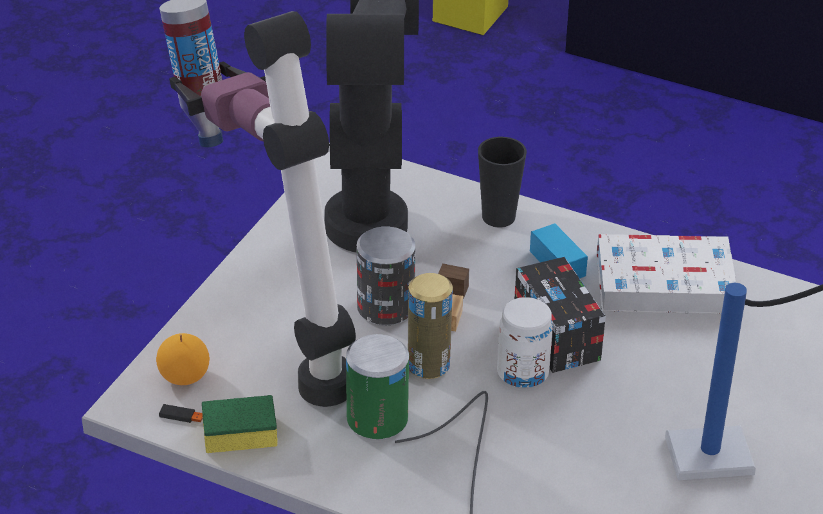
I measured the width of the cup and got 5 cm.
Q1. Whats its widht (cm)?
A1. 5 cm

